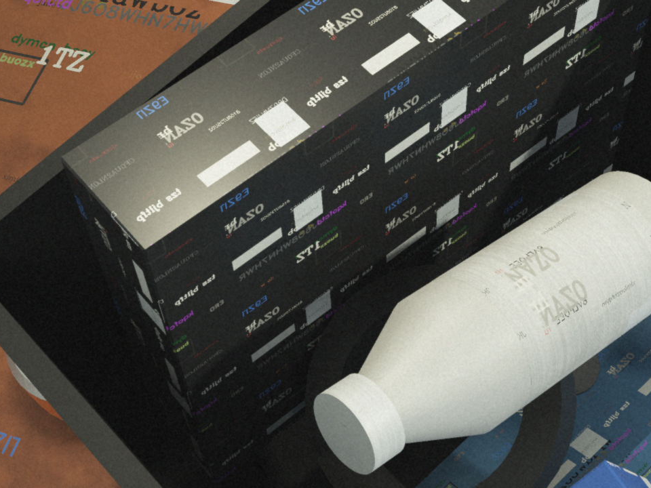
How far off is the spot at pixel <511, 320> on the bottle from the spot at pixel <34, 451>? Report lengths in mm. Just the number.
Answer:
330
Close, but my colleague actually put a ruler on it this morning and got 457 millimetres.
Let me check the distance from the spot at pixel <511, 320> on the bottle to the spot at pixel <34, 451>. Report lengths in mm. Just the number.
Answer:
457
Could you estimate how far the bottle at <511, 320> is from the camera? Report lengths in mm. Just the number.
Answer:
583
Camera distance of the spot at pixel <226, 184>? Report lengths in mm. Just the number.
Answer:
572
